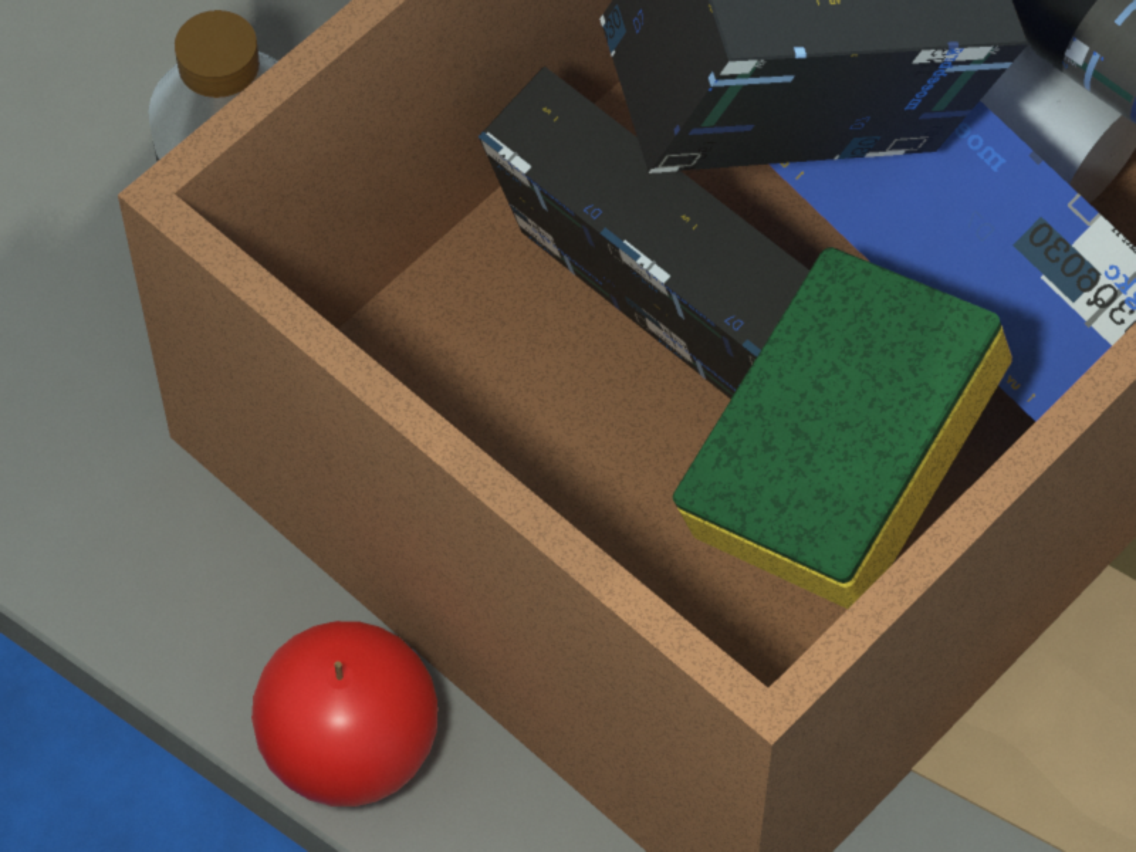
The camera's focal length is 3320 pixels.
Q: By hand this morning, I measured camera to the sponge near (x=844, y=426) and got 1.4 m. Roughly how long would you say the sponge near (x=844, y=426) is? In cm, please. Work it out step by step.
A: Depth = 140.0 cm (as stated)
Endpoints: (759, 567), (926, 285)
Apparent size = √((926 − 759)² + (567 − 285)²) = 328 px
Actual size = depth × apparent size / focal length = 140.0 × 328 / 3320 = 13.8 cm
